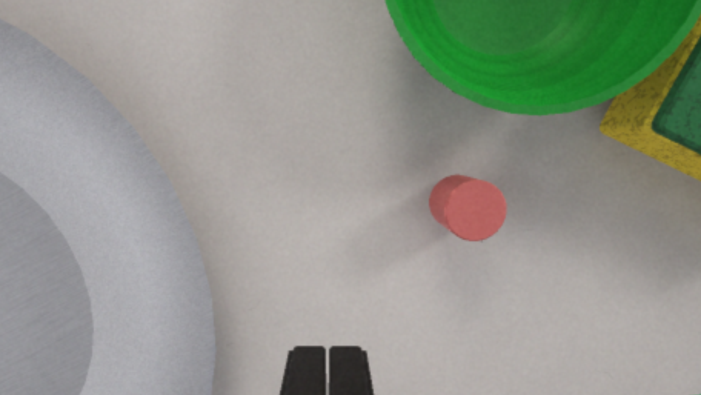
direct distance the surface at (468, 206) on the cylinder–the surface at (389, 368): 84 mm.
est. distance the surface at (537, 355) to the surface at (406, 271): 70 mm.
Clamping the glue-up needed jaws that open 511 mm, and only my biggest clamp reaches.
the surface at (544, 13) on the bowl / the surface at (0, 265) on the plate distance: 241 mm.
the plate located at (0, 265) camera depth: 177 mm.
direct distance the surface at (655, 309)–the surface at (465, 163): 106 mm.
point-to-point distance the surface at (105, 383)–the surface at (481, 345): 165 mm.
